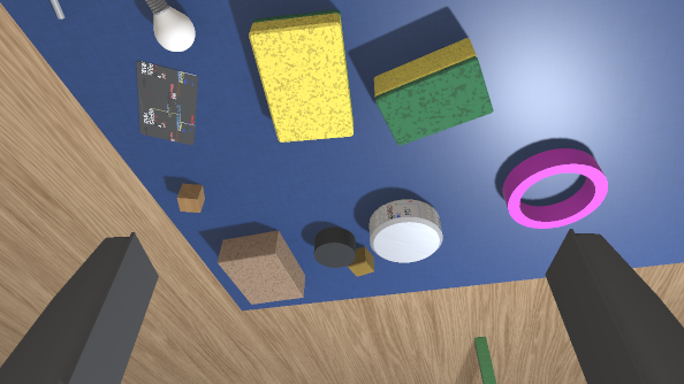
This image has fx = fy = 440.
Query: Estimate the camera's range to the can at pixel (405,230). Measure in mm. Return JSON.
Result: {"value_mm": 497}
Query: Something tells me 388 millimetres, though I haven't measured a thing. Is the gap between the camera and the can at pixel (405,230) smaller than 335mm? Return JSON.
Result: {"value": false}
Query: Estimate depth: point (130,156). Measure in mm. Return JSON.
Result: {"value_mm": 470}
